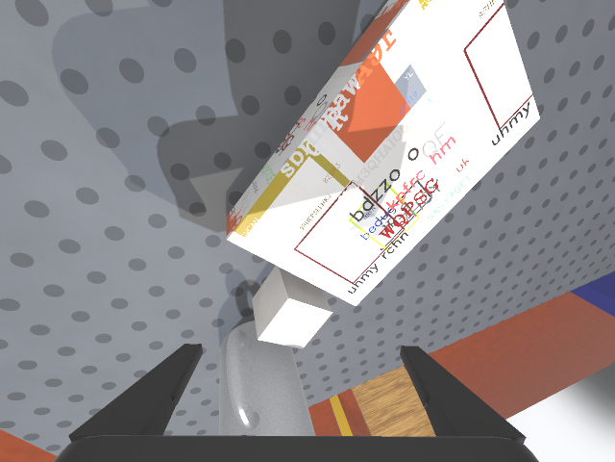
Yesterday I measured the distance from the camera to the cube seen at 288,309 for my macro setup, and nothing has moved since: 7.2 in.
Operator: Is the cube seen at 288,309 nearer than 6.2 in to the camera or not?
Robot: No.
